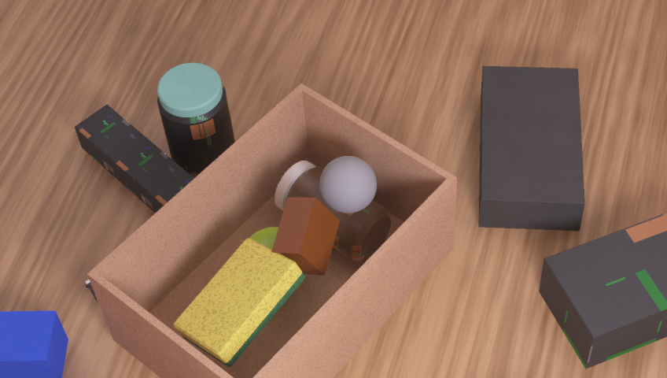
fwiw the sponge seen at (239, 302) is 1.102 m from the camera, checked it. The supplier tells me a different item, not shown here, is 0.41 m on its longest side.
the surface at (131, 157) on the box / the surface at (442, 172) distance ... 0.352 m
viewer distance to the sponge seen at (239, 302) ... 1.102 m
